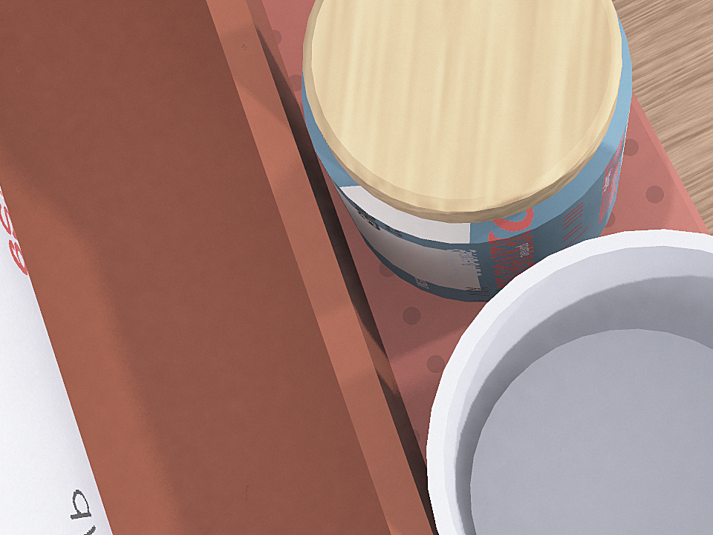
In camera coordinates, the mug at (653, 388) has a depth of 43.2 centimeters.
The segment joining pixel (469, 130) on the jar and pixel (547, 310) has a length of 4.6 centimeters.
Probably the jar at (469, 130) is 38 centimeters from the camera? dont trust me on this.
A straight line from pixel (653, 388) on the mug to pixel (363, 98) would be 12.1 centimeters long.
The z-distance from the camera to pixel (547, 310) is 37.3 centimeters.
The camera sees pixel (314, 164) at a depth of 42.7 centimeters.
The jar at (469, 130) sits 34.8 centimeters from the camera.
